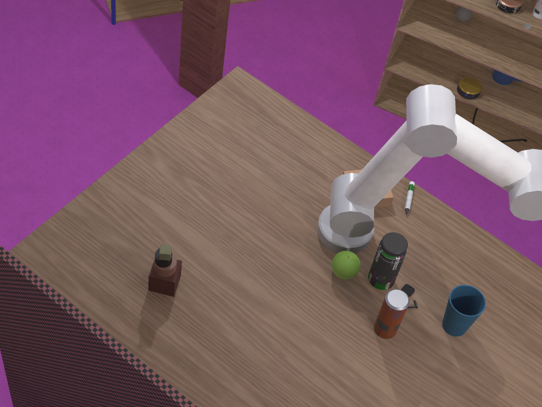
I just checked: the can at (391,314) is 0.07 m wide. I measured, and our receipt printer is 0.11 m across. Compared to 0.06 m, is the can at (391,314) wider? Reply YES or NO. YES.
